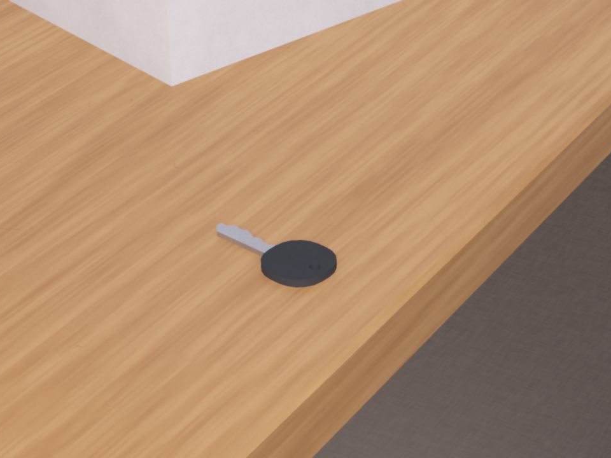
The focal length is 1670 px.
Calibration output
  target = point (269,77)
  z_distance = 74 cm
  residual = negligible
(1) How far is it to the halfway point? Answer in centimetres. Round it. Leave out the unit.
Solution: 37
